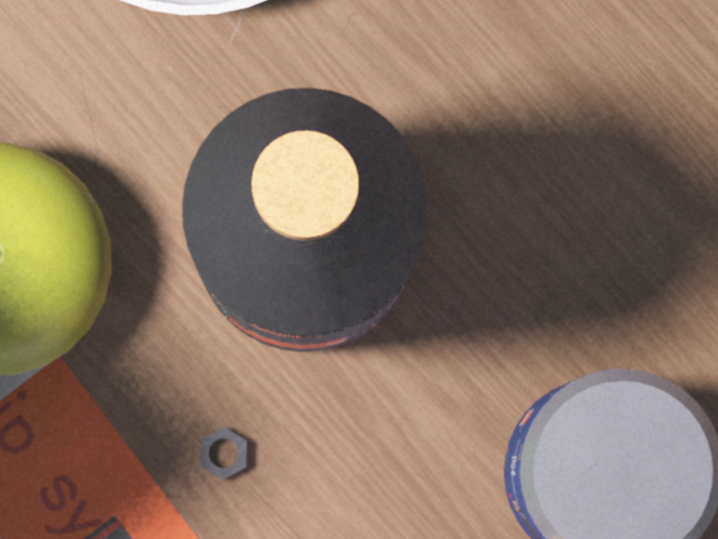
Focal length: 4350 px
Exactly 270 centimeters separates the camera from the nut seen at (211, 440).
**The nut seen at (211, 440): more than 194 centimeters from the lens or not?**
yep

